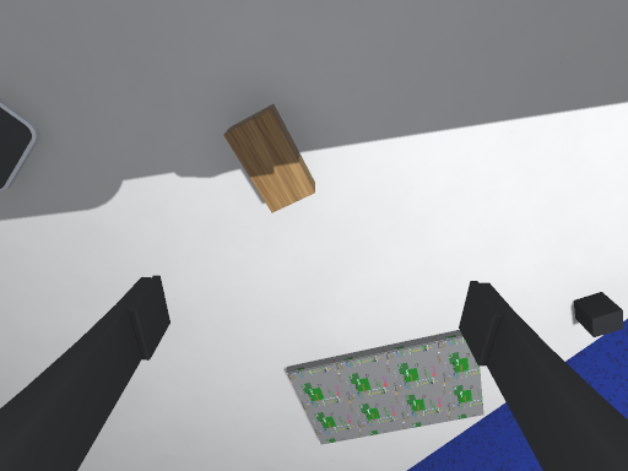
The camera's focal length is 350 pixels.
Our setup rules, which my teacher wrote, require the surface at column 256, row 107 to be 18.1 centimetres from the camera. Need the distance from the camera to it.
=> 26.6 centimetres.
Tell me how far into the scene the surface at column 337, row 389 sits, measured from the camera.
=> 41 centimetres.
